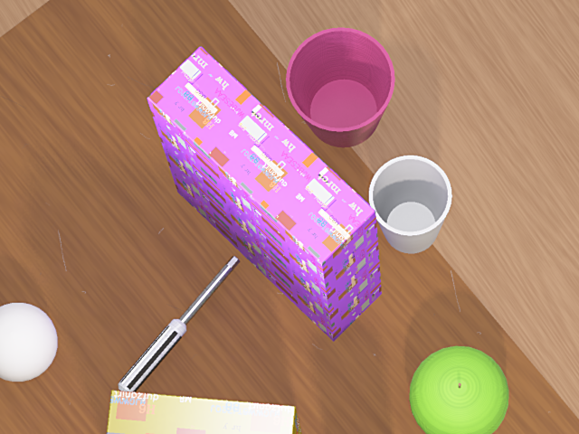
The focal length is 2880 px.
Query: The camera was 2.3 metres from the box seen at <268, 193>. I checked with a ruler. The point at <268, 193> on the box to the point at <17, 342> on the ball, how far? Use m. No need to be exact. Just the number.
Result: 0.3
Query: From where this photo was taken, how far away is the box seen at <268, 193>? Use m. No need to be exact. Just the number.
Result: 2.3
